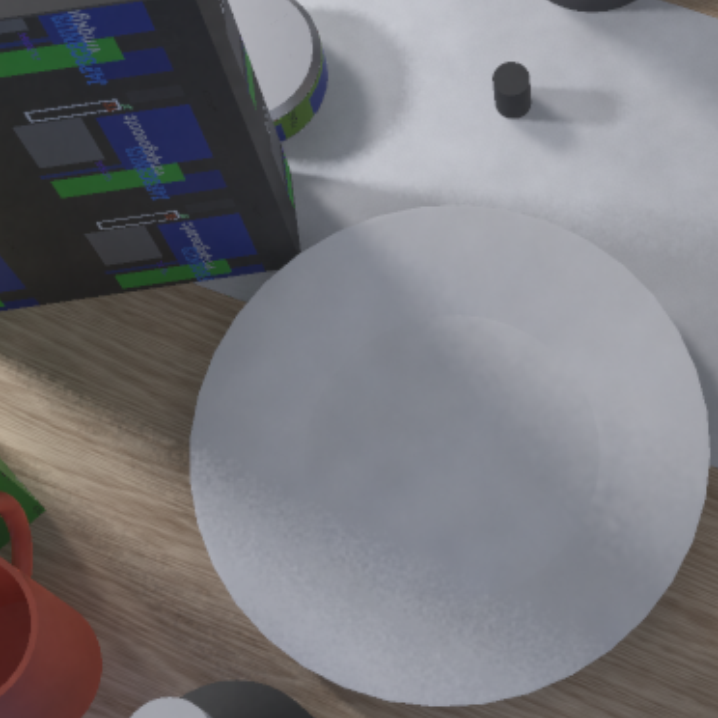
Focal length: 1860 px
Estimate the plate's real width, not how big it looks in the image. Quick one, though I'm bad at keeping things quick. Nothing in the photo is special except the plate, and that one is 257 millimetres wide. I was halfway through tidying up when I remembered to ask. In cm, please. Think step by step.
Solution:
Actual span ≈ 25.7 cm (as stated)
No estimate is needed, so the answer is 25.7 cm.
